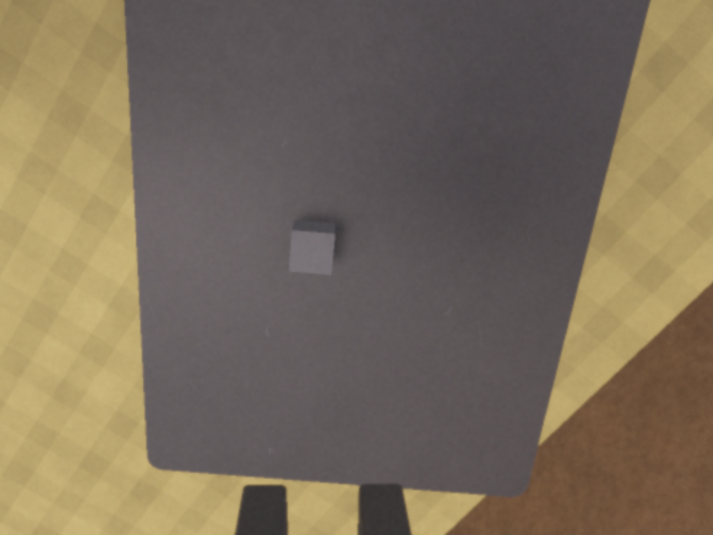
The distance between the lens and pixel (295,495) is 43.9 centimeters.
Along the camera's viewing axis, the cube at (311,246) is 34.4 centimeters out.
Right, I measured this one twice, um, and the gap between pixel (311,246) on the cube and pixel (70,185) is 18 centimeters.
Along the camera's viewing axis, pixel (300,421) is 45.5 centimeters out.
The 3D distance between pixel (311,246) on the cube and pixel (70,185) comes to 18 centimeters.
